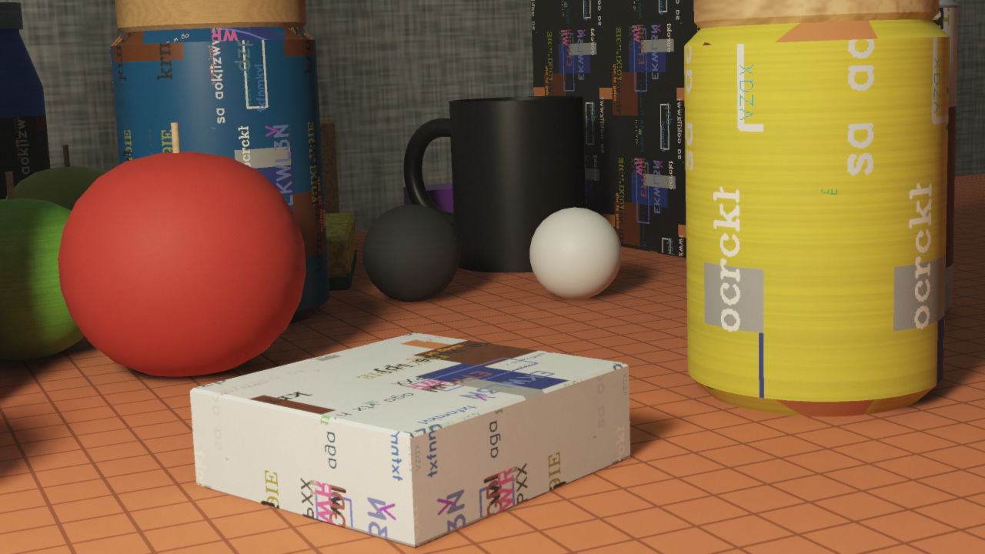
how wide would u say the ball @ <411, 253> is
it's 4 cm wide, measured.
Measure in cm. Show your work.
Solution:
True size = 4.0 cm (your figure)
There's nothing to calculate: the width is 4.0 cm.
